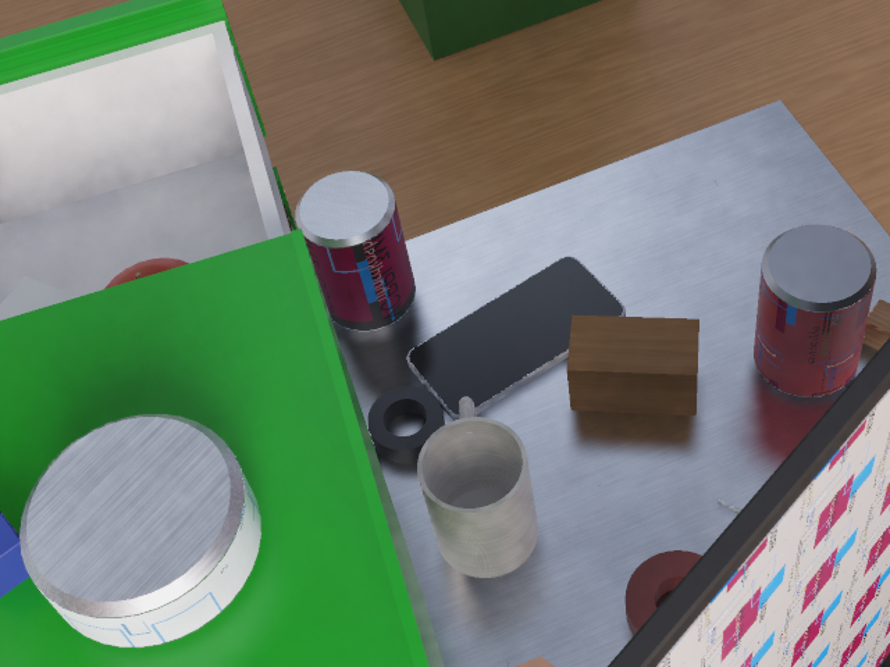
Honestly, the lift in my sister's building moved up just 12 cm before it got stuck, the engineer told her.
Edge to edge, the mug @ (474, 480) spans 7 cm.
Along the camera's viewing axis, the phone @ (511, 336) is 101 cm out.
